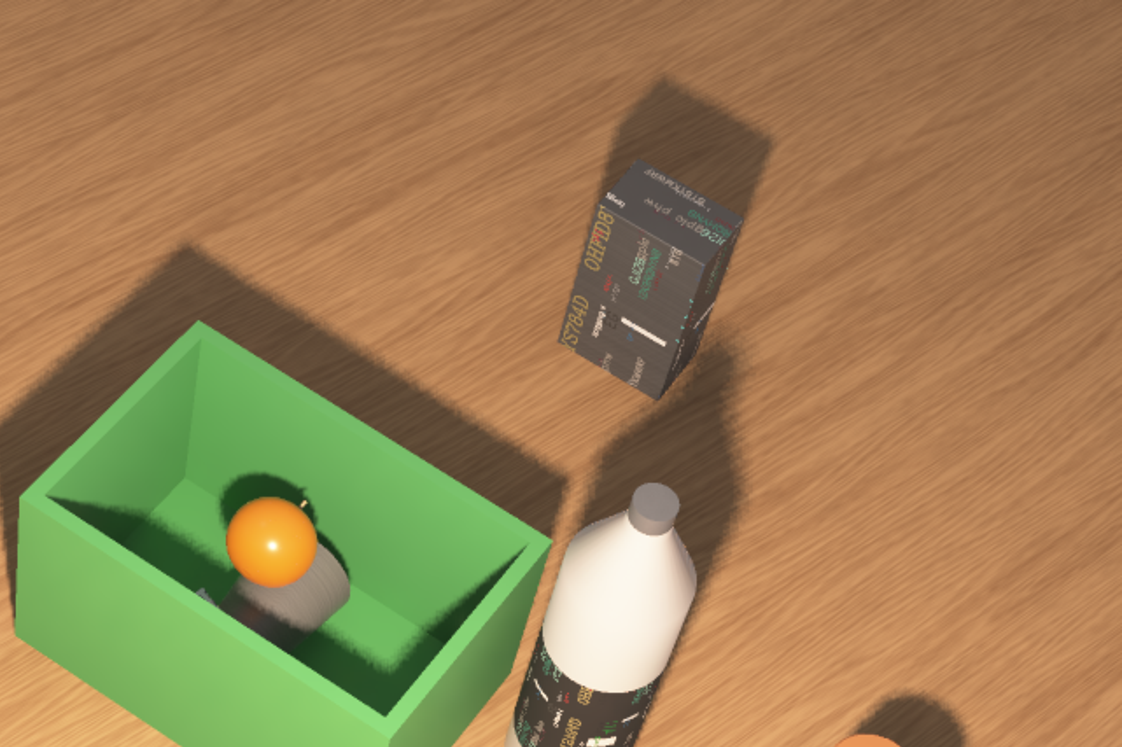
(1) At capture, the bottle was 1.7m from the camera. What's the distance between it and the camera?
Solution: Seen from the camera, the bottle lies at a depth of 1.7m.
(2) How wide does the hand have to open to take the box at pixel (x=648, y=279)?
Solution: The box at pixel (x=648, y=279) measures 0.1m across.
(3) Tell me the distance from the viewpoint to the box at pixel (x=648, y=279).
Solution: Along the camera's viewing axis, the box at pixel (x=648, y=279) is 1.99m out.
